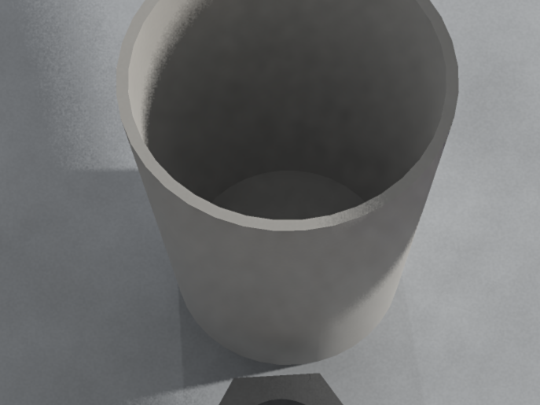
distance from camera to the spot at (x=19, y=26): 120.5 cm
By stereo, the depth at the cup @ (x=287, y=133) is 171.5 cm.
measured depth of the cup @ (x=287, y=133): 171.5 cm
